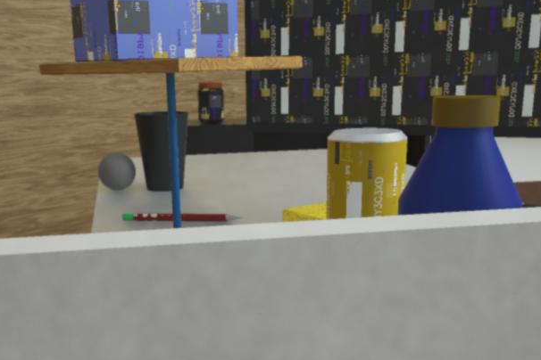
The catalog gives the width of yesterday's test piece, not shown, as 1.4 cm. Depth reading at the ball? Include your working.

True size ≈ 5.4 cm
Opposite edges: (98, 171), (135, 171)
Apparent size = 135 - 98 = 37 px
Focal length ≈ 690 px
Depth = focal length × true size / apparent size = 690 × 5.4 / 37 = 100.7 cm
